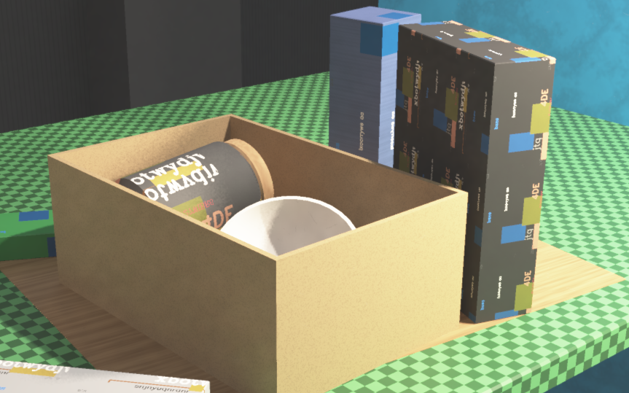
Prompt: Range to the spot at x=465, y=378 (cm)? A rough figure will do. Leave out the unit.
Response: 78

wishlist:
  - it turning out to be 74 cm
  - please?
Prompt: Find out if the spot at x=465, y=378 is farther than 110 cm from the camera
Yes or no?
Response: No.

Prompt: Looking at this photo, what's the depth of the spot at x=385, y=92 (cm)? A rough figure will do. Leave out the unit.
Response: 111

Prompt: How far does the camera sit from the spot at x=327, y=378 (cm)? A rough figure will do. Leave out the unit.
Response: 76

